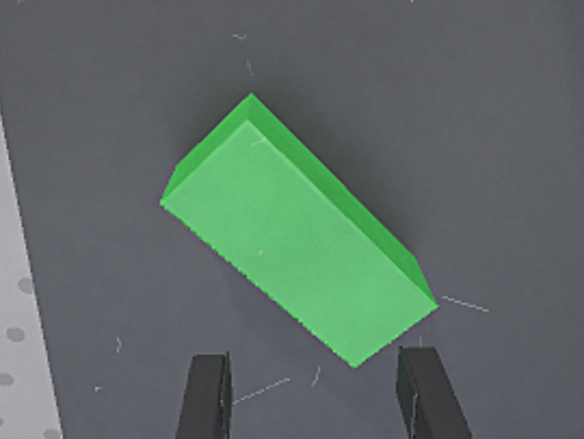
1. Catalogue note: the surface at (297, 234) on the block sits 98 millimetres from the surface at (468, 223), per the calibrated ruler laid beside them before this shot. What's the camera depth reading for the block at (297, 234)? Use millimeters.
210 millimetres
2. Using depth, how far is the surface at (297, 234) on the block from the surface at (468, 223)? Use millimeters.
98 millimetres
